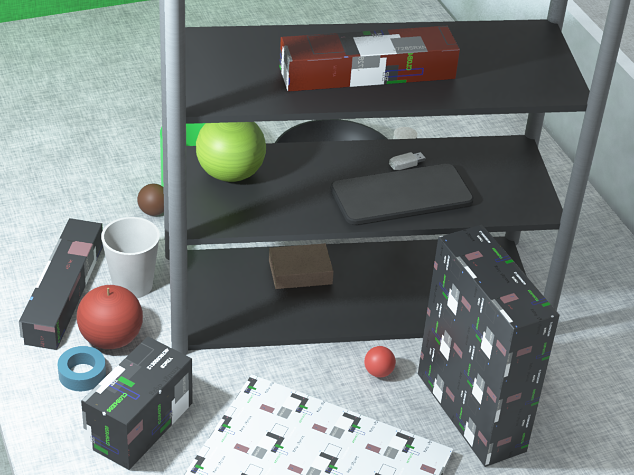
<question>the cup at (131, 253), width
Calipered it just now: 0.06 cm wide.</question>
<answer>I think there's been a mix-up: it looks like 0.06 m, not 0.06 cm.</answer>
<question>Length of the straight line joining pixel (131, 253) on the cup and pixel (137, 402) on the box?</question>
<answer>0.23 m</answer>
